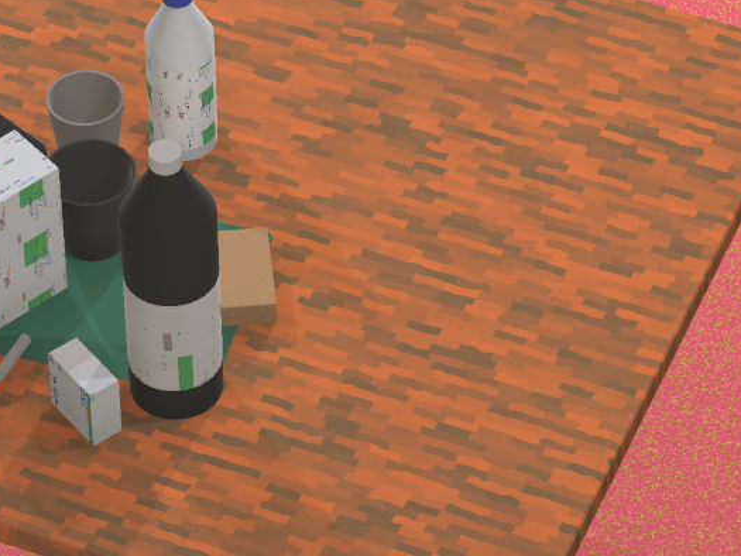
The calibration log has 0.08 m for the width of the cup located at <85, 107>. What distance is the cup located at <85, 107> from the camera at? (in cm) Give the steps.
Physical size = 8.0 cm (from the question)
Edge pixels: (49, 110), (122, 106)
Apparent size = sqrt((122 - 49)**2 + (110 - 106)**2) = 73 px
Focal length ~ 4780 px
Distance from the camera = focal length * physical size / apparent size = 4780 * 8.0 / 73 = 523.8 cm
